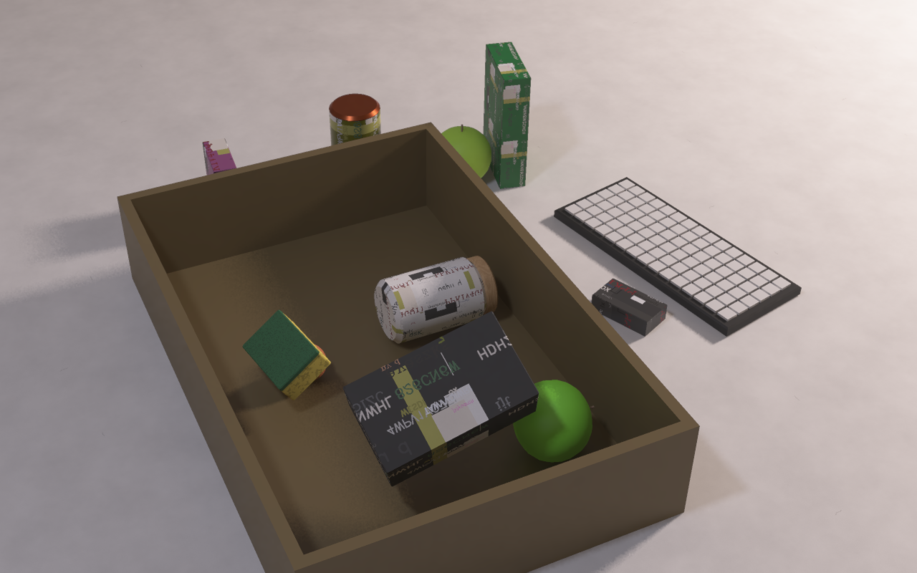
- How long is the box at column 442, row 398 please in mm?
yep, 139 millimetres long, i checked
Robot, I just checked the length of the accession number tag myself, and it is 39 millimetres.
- 139 millimetres
